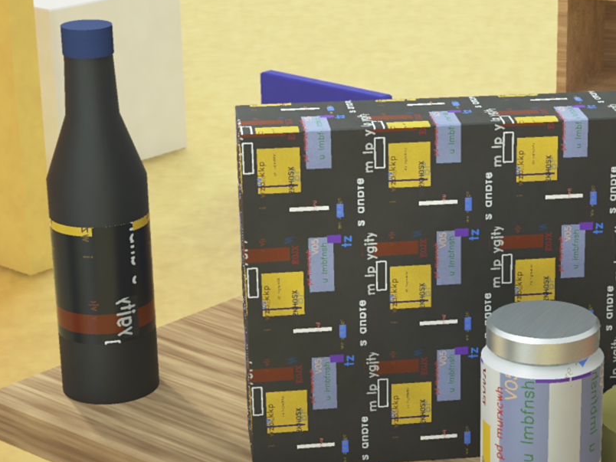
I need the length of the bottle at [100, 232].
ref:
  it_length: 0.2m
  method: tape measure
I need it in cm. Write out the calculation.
True size: about 20.0 cm (from the question)
No estimate is needed, so the answer is 20.0 cm.
